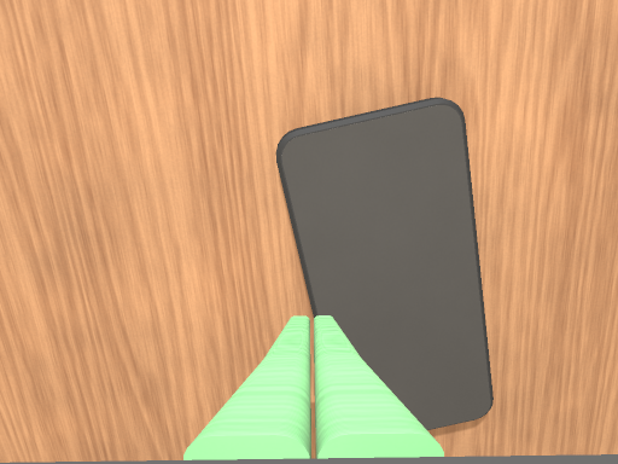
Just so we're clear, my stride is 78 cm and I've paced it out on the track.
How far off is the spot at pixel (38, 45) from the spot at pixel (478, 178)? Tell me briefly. Roughly 16.2 cm.
